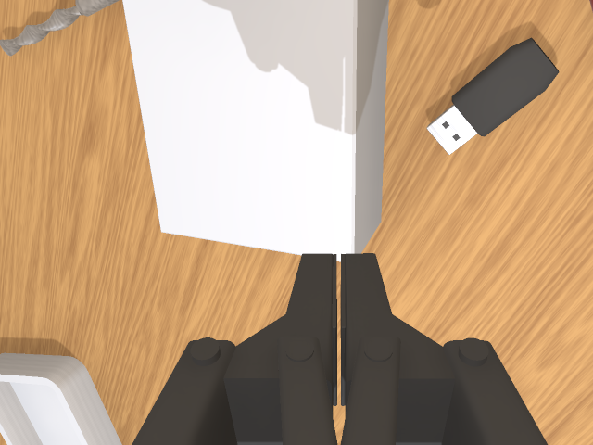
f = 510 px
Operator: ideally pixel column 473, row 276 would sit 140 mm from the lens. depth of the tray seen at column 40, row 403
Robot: 339 mm
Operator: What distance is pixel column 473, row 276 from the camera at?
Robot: 187 mm
